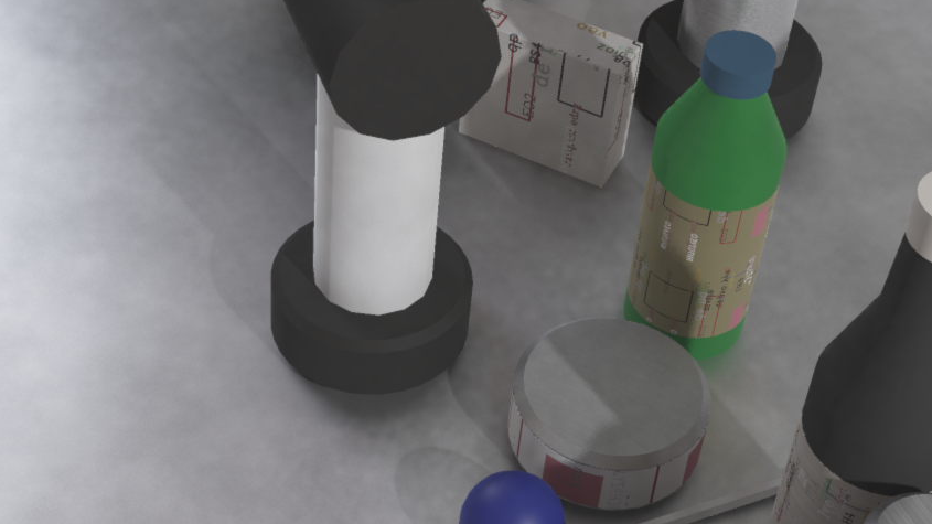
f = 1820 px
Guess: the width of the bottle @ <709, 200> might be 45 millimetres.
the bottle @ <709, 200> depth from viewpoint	770 millimetres
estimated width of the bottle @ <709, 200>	55 millimetres
